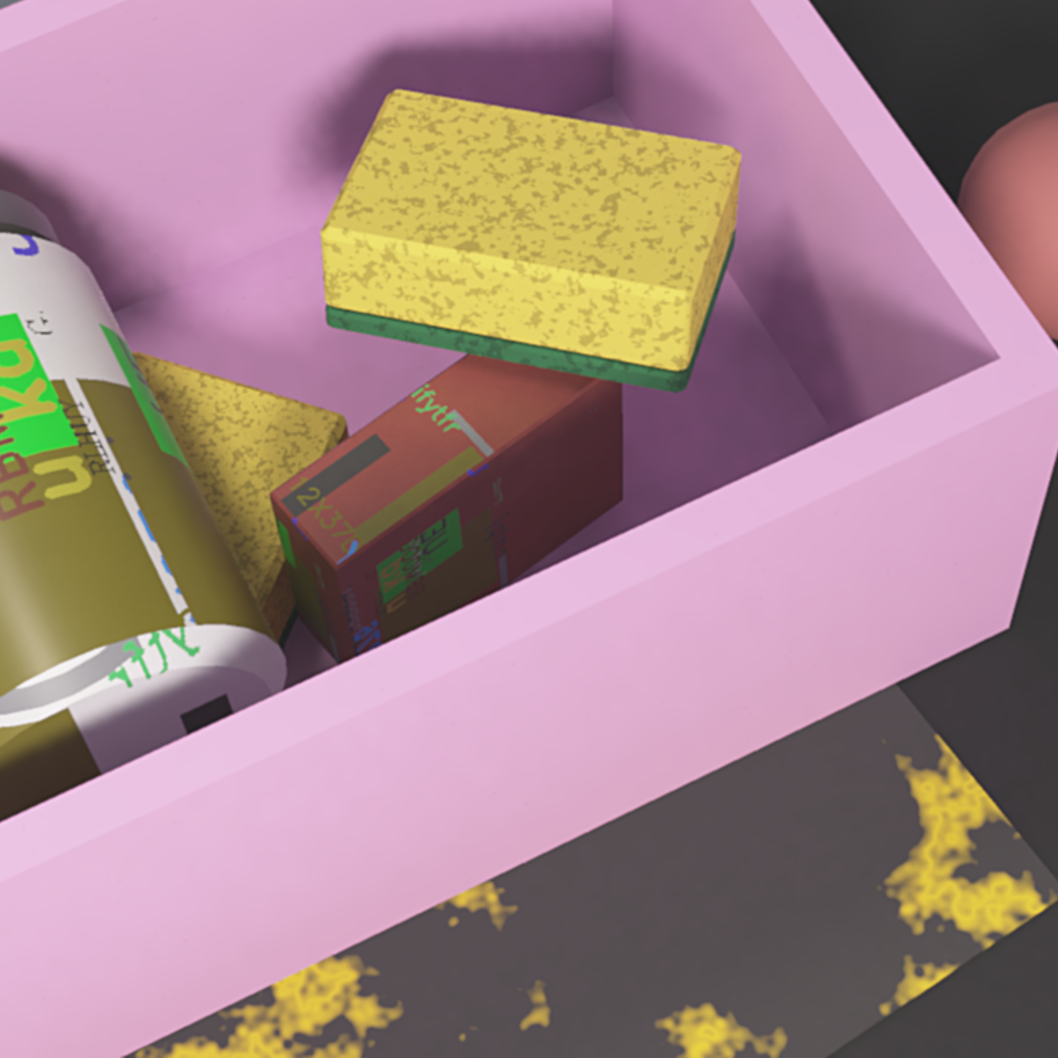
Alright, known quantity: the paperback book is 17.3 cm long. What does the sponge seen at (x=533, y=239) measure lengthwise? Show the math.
Distance from the camera ≈ 62.6 cm
Edge pixels: (334, 200), (724, 273)
Span in pixels = √((724 − 334)² + (273 − 200)²) = 397 px
Focal length ≈ 2730 px
True span = distance from the camera × span in pixels / focal length = 62.6 × 397 / 2730 = 9.1 cm
